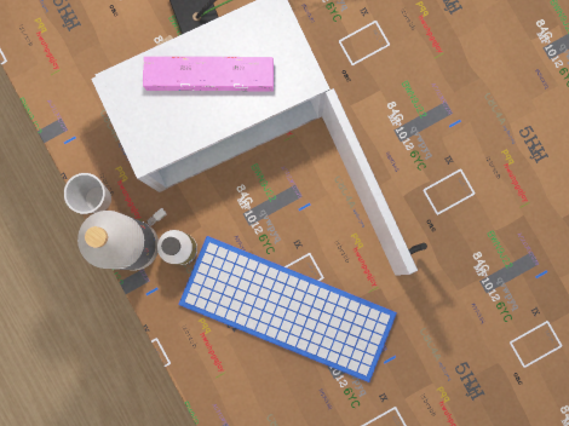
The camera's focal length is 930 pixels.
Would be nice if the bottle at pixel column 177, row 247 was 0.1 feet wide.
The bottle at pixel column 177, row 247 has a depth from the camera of 4.9 feet.
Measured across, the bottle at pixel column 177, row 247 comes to 0.2 feet.
